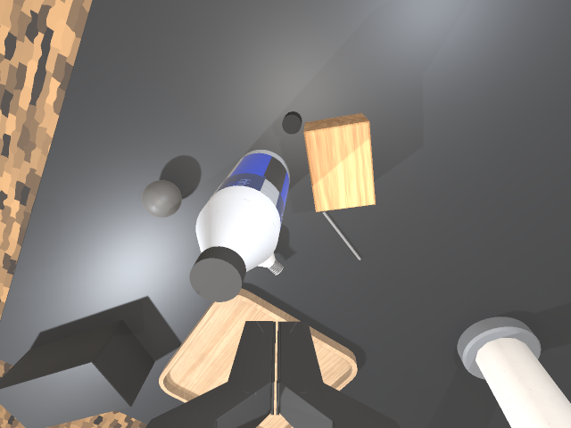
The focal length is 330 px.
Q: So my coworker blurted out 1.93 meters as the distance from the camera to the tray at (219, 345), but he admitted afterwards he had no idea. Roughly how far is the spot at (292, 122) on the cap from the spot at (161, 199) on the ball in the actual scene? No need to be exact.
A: Approximately 0.15 meters
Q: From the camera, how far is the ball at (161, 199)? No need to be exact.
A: Approximately 0.34 meters
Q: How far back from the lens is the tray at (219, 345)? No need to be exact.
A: Approximately 0.46 meters
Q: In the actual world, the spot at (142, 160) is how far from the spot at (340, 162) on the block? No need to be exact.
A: Approximately 0.21 meters
